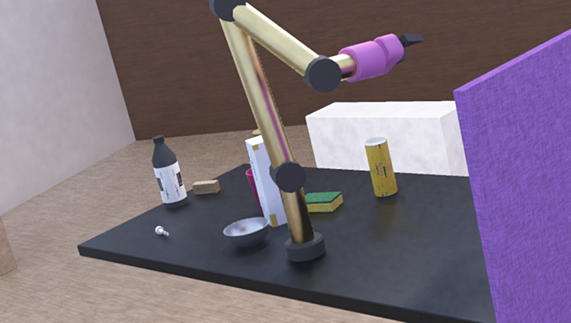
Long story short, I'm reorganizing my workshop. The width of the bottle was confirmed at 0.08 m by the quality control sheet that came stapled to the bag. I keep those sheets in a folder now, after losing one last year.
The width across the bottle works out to 0.08 m.
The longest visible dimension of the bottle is 0.25 m.
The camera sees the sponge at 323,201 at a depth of 2.8 m.
